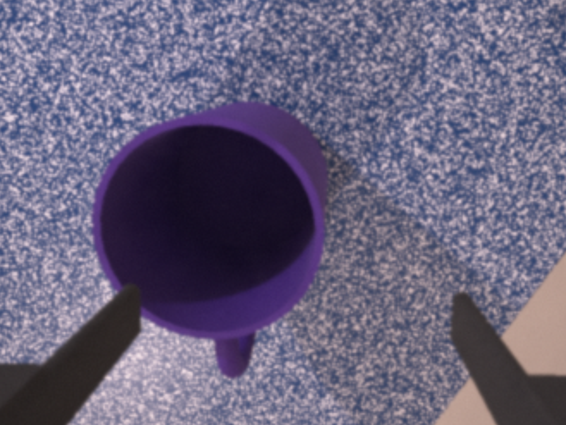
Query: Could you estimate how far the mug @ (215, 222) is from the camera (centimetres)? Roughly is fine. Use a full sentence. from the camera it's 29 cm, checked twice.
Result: The z-distance from the camera to the mug @ (215, 222) is 29 cm.
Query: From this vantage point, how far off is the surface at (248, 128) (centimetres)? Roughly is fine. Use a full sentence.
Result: Seen from the camera, the surface at (248, 128) lies at a depth of 18 cm.
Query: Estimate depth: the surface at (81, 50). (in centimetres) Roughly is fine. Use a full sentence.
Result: The surface at (81, 50) is at a depth of 28 cm.
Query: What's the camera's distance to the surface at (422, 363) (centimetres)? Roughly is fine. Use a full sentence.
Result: In camera coordinates, the surface at (422, 363) has a depth of 30 cm.
